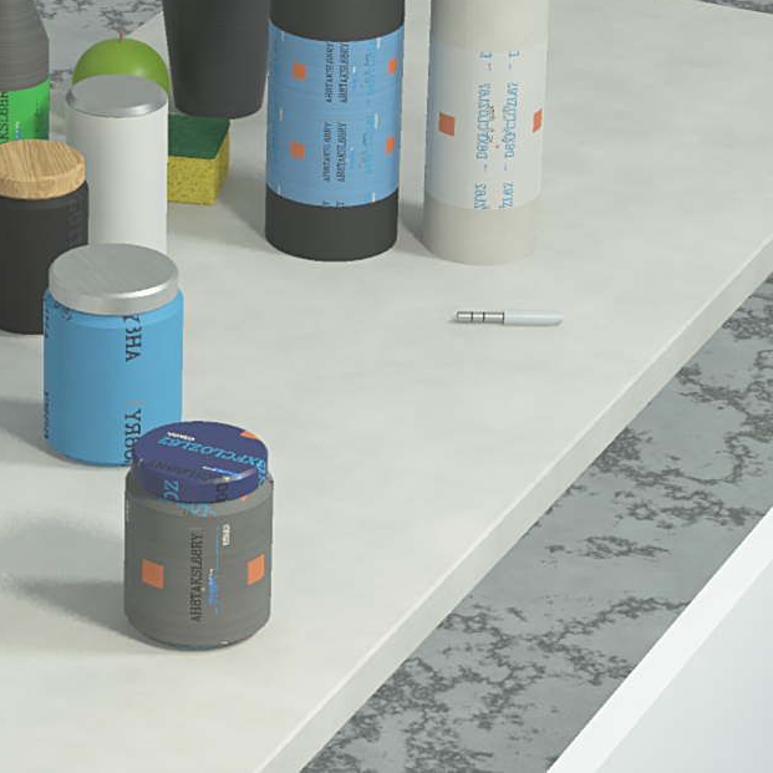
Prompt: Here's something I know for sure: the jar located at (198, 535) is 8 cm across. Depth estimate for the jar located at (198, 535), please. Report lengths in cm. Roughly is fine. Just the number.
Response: 253

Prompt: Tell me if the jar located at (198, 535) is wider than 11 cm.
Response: No

